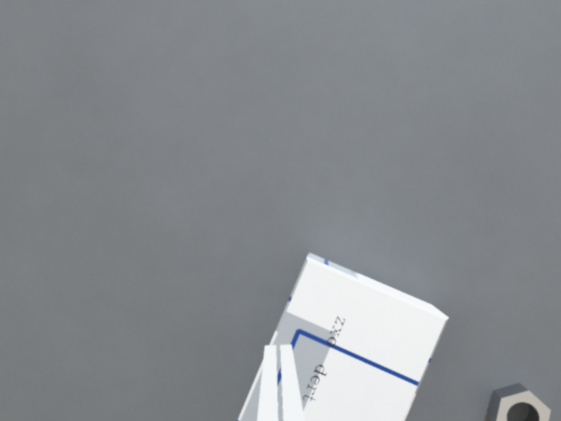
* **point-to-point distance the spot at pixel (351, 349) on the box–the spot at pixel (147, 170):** 9.7cm
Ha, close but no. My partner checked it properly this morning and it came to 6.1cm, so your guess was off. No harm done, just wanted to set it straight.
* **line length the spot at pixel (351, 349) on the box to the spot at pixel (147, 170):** 6.1cm
